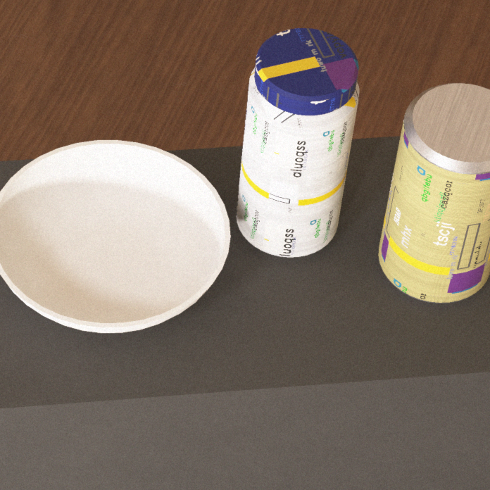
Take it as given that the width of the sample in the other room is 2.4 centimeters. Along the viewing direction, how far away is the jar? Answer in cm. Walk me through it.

Actual span ≈ 5.9 cm
Edges: (243, 137), (350, 147)
Span in the image = √((350 − 243)² + (147 − 137)²) = 107 px
Focal length ≈ 1830 px
Depth = focal length × actual span ÷ span in the image = 1830 × 5.9 ÷ 107 = 100.9 cm
